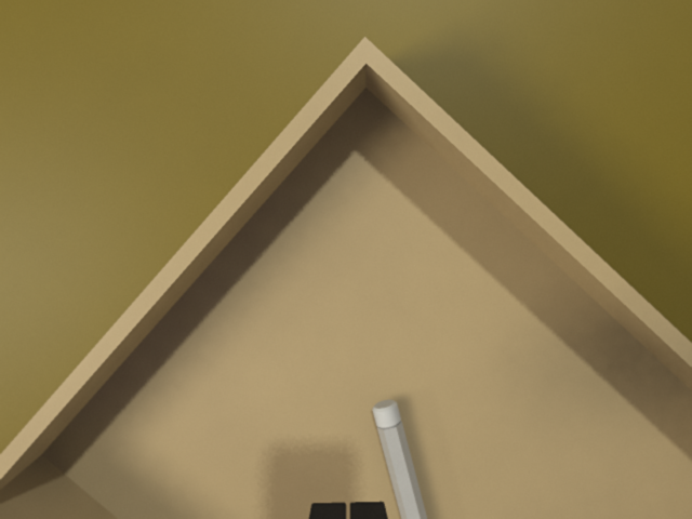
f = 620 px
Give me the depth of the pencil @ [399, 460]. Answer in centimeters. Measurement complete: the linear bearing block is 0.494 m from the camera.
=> 24.6 cm.
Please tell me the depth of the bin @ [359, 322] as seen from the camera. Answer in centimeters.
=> 24.9 cm.
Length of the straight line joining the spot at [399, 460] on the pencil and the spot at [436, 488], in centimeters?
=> 2.5 cm.
